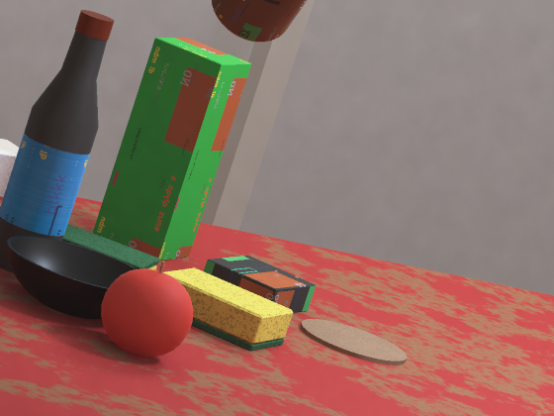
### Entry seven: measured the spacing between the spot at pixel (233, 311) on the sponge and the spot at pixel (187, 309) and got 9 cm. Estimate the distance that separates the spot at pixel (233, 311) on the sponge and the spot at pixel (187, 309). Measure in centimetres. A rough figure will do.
9

